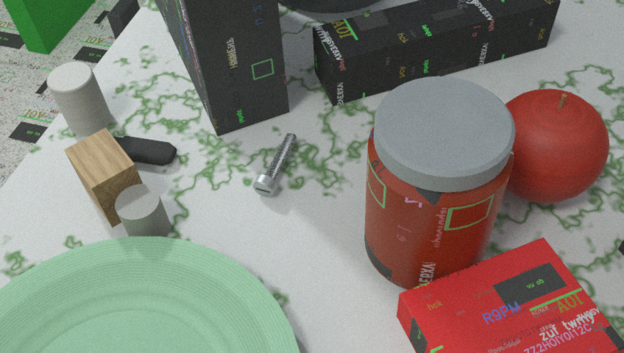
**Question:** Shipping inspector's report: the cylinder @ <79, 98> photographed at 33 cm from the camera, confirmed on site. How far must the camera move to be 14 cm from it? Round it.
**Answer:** 19 cm

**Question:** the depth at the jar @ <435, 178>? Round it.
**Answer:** 22 cm

